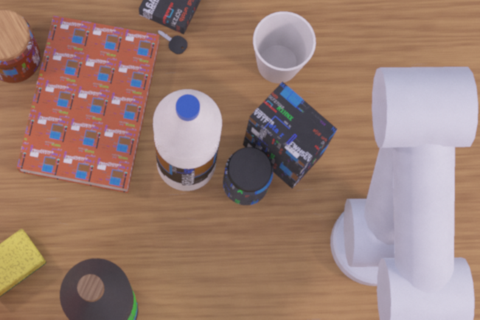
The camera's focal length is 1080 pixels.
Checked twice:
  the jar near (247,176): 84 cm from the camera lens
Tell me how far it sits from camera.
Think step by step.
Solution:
Distance = 84.0 cm (your figure)
There's nothing to calculate: the depth is 84.0 cm.
